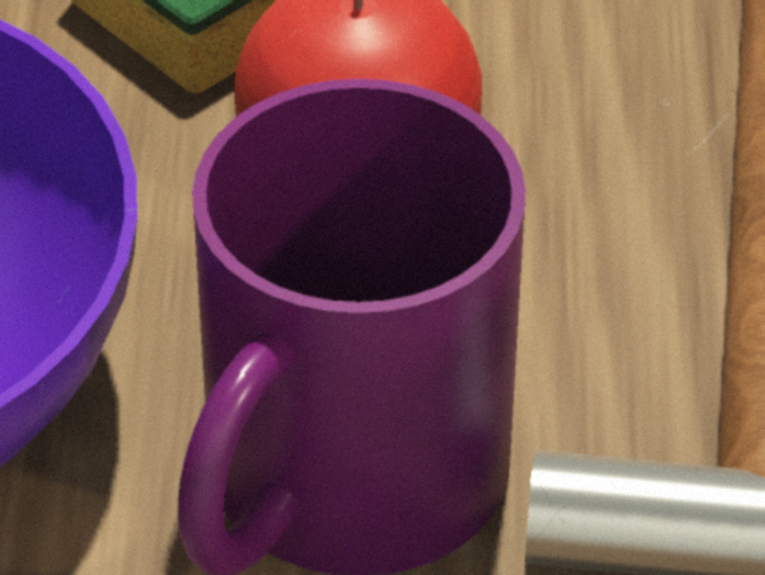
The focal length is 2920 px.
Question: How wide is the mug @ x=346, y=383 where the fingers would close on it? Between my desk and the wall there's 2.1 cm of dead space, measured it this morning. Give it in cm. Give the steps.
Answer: Depth ~ 65.3 cm
Opposite edges: (199, 323), (515, 338)
Size in pixels = sqrt((515 - 199)**2 + (338 - 323)**2) = 316 px
Actual size = depth * size in pixels / focal length = 65.3 * 316 / 2920 = 7.1 cm
